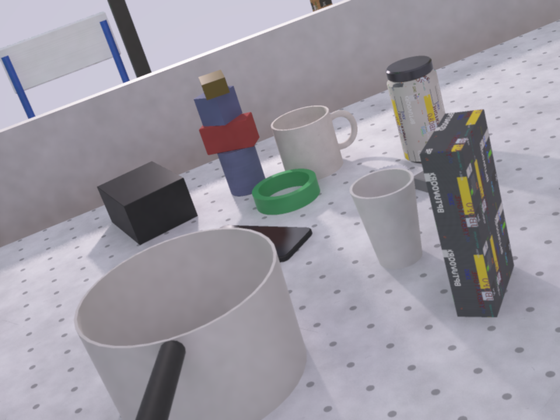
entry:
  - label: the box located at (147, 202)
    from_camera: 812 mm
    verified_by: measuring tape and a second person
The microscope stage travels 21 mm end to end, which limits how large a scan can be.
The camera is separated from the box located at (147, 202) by 812 mm.
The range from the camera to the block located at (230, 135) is 831 mm.
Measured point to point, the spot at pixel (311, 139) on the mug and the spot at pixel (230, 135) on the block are 87 mm apart.
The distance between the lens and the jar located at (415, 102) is 763 mm.
